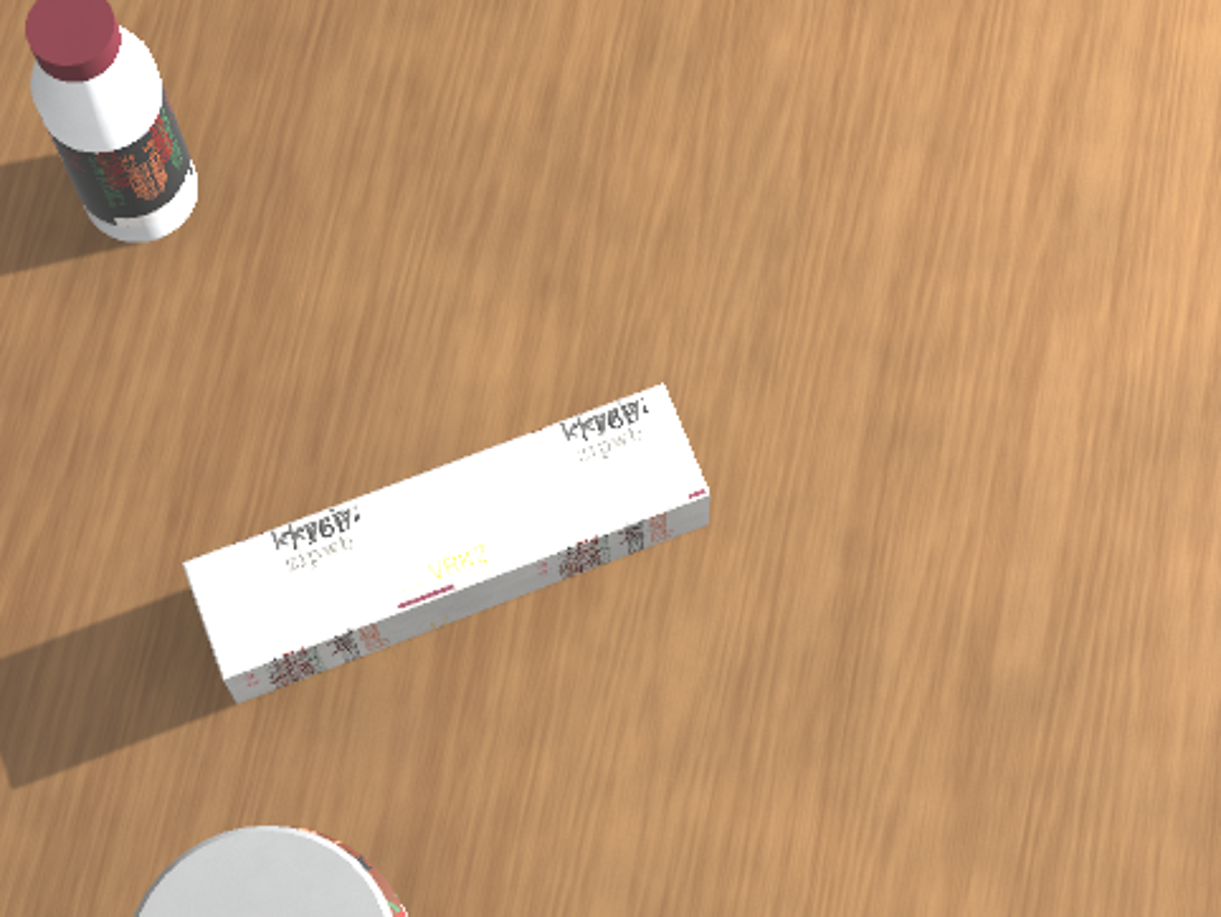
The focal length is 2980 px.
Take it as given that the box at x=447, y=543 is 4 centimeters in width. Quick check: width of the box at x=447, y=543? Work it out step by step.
Physical size = 4.0 cm (your figure)
So the width is 4.0 cm.
